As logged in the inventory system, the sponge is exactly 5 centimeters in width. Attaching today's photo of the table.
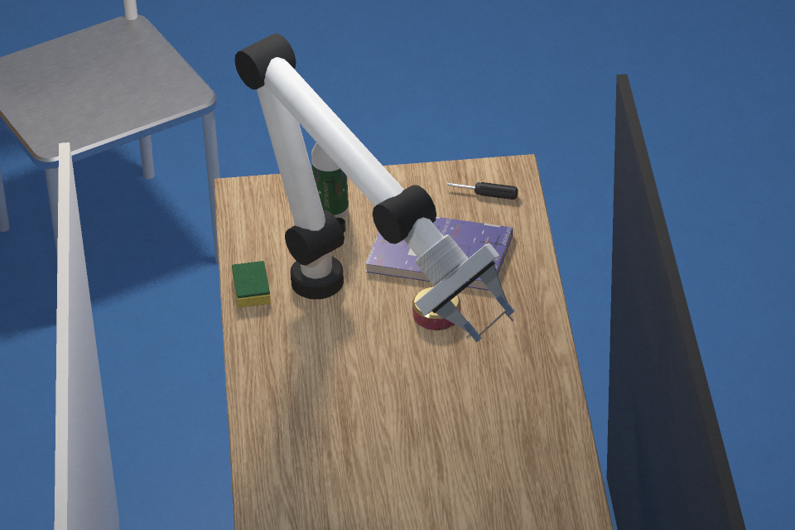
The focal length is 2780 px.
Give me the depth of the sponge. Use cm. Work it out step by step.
Physical size ~ 5.0 cm (from the question)
Endpoints: (234, 286), (267, 282)
Size in the image = sqrt((267 - 234)**2 + (286 - 282)**2) = 33 px
Depth = focal length * physical size / size in the image = 2780 * 5.0 / 33 = 421.2 cm
